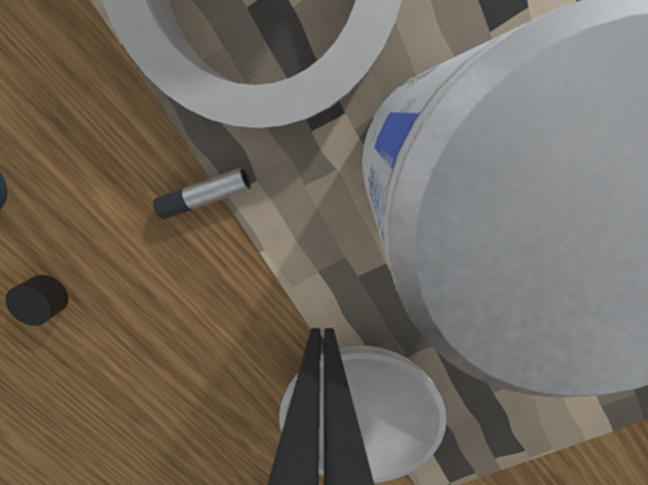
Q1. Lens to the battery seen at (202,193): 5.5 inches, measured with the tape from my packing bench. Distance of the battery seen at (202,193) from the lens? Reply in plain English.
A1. The answer is 5.5 inches.

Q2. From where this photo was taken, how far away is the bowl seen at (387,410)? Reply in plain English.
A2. 6.9 inches.

